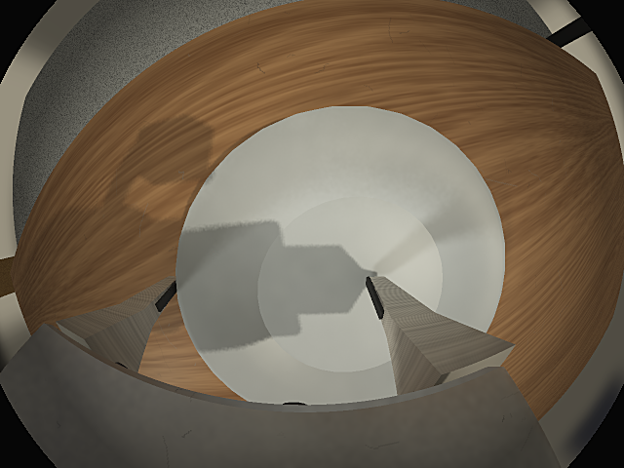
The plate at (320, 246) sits 9.2 cm from the camera.
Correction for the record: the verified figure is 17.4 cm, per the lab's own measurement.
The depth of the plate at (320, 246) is 17.4 cm.
